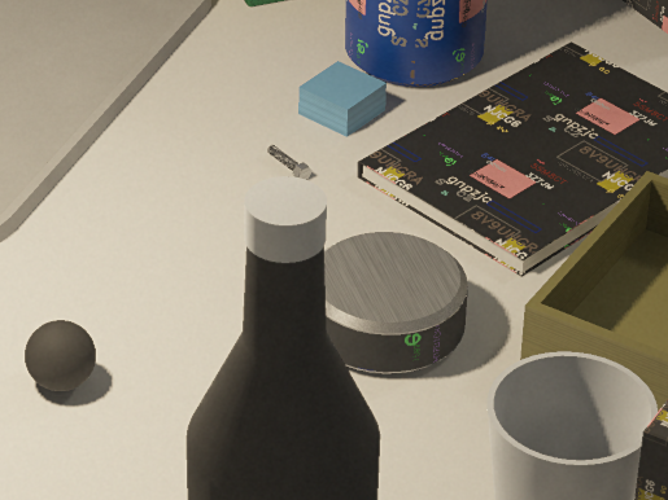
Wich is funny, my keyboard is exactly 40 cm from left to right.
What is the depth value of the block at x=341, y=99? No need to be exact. 144 cm
